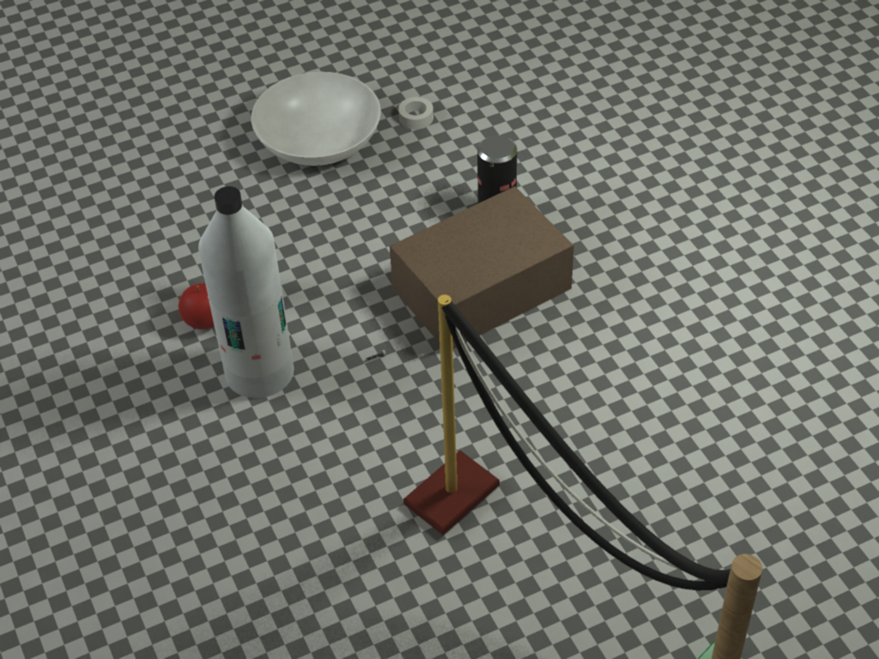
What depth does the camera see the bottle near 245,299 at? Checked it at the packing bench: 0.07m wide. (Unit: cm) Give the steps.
True span = 7.0 cm (from the question)
Opposite edges: (209, 297), (281, 285)
Span in pixels = sqrt((281 - 209)**2 + (297 - 285)**2) = 73 px
Focal length ~ 1530 px
Distance = focal length * true span / span in pixels = 1530 * 7.0 / 73 = 146.7 cm
